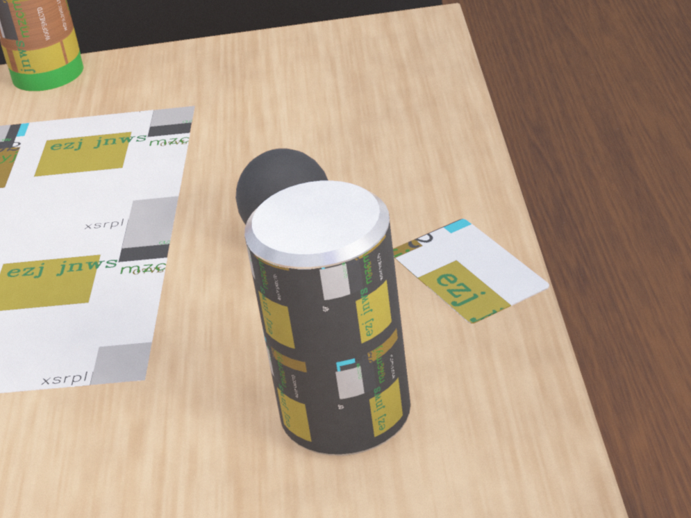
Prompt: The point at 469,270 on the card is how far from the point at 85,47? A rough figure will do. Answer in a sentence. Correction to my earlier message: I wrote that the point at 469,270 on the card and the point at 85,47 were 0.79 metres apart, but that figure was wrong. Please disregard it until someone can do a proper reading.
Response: As the crow flies, the point at 469,270 on the card to the point at 85,47 is 0.68 metres.

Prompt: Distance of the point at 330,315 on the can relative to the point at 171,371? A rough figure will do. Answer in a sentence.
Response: Between the point at 330,315 on the can and the point at 171,371, the distance is 0.16 metres.

